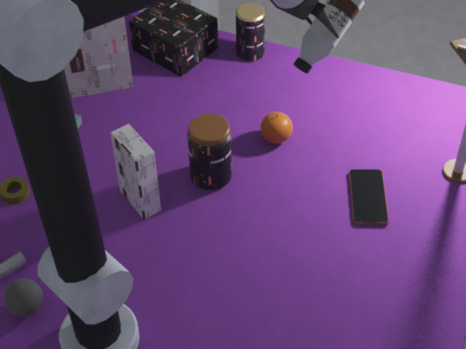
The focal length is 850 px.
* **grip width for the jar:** 0.08 m
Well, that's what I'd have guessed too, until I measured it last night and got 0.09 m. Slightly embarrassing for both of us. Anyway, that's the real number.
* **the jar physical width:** 0.09 m
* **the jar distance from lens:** 1.8 m
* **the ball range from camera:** 1.63 m
